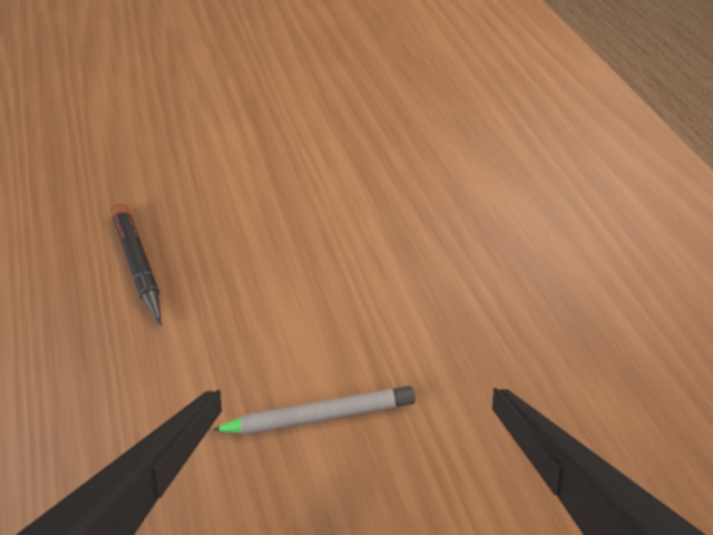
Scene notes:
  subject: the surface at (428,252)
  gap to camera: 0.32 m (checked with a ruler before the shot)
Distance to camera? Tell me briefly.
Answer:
No need to estimate: it's 0.32 m.
